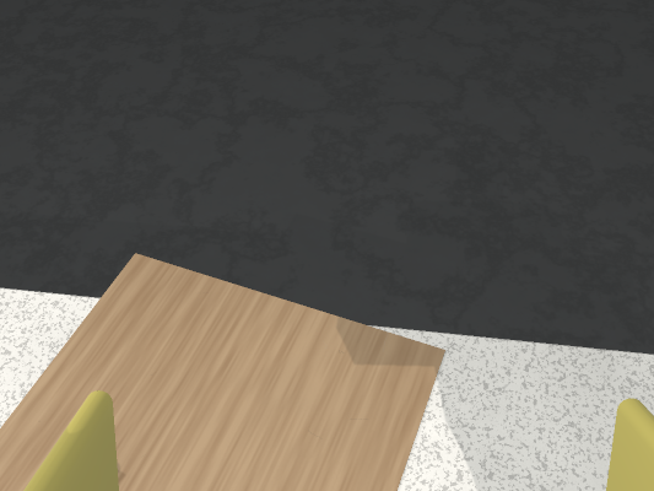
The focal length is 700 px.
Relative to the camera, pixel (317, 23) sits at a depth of 2132 mm.
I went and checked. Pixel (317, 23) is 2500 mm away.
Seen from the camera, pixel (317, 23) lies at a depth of 2500 mm.
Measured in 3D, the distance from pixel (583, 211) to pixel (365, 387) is 1545 mm.
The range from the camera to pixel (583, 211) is 1845 mm.
